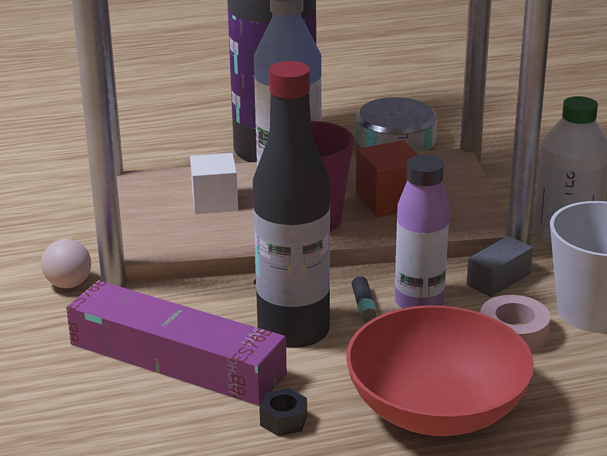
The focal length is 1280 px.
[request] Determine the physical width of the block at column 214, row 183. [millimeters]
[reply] 42
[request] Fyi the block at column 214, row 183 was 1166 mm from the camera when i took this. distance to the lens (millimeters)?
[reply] 1166
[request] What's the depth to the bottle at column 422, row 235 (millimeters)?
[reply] 1030
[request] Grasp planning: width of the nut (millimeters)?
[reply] 34
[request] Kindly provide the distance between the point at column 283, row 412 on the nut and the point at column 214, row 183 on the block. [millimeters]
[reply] 302
